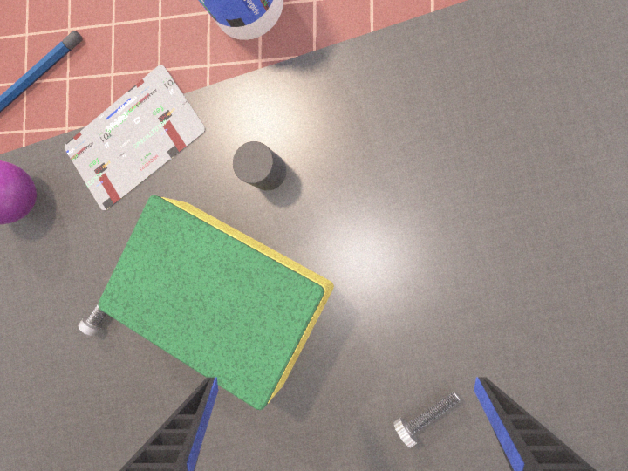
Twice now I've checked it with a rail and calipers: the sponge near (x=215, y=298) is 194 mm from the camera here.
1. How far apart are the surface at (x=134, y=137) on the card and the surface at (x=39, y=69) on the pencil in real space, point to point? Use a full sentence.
The surface at (x=134, y=137) on the card and the surface at (x=39, y=69) on the pencil are 78 mm apart.
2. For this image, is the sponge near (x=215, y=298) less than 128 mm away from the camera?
No
